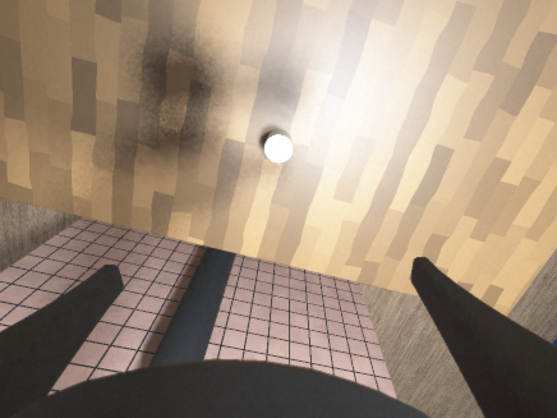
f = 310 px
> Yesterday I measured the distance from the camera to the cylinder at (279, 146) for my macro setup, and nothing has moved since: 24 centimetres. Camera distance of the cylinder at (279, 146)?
24 centimetres
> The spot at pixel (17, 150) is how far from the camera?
~28.1 centimetres
